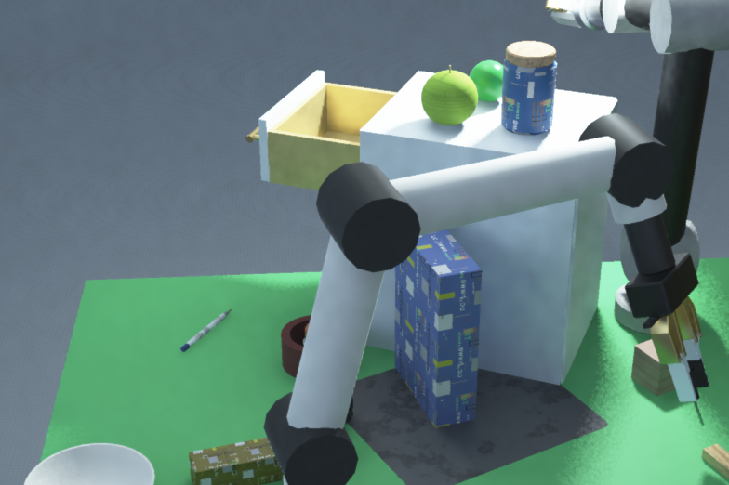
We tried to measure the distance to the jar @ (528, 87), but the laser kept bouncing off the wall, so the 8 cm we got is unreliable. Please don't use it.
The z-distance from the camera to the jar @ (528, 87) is 167 cm.
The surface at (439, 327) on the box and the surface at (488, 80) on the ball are 37 cm apart.
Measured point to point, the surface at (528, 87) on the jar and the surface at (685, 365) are 41 cm apart.
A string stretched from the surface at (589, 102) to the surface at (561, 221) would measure 22 cm.
